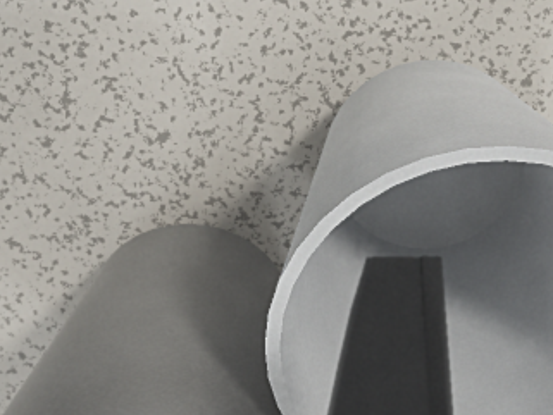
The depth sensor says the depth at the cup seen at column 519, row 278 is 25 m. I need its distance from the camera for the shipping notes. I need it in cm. That 25 m doesn't fit this picture. I'd estimate 25 cm.
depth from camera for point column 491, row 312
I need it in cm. about 24.9 cm
